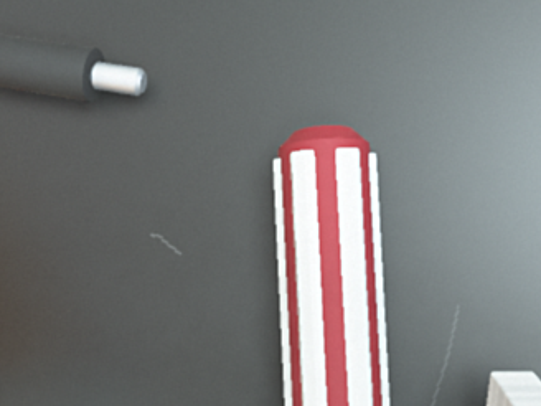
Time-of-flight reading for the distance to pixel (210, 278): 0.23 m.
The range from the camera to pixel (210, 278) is 0.23 m.
